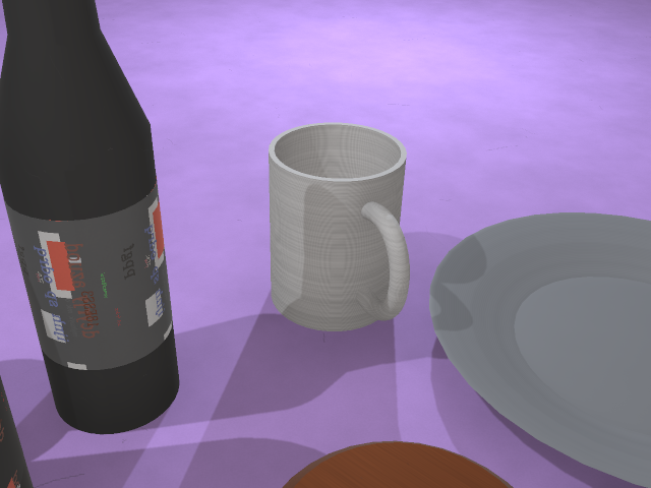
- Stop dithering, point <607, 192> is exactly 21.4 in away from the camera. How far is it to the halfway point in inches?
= 10.7
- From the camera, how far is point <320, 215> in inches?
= 13.9
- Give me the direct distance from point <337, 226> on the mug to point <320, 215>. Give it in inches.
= 0.4
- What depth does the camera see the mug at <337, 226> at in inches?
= 14
